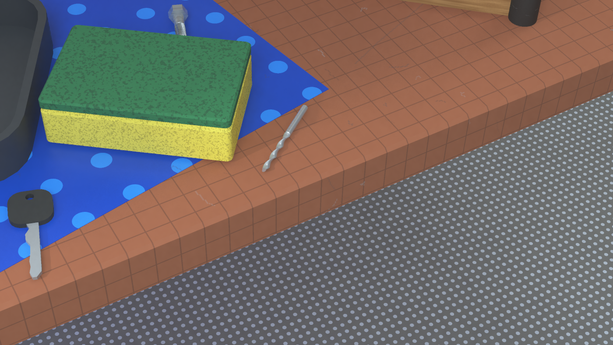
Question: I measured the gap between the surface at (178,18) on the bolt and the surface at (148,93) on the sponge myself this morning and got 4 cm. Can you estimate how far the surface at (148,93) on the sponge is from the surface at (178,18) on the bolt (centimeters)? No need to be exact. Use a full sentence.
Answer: In the real scene, the surface at (178,18) on the bolt and the surface at (148,93) on the sponge are separated by 4 cm, point to point.

